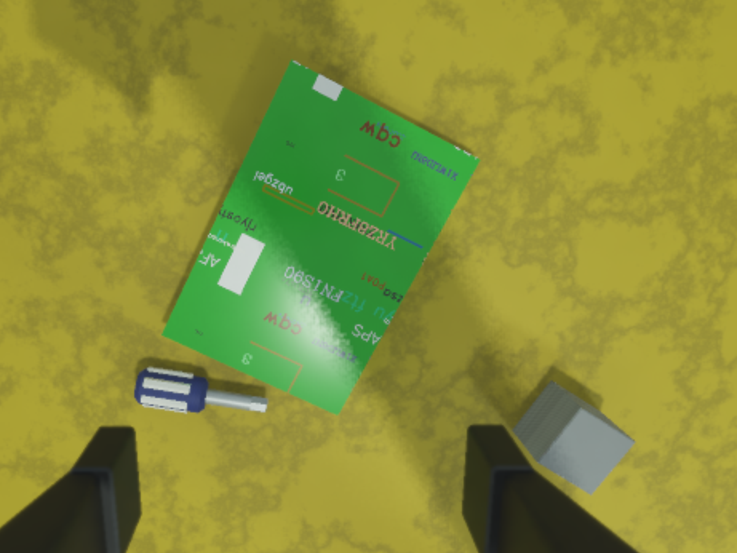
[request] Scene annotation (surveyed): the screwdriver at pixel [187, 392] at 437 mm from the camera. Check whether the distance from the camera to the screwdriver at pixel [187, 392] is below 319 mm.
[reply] No.
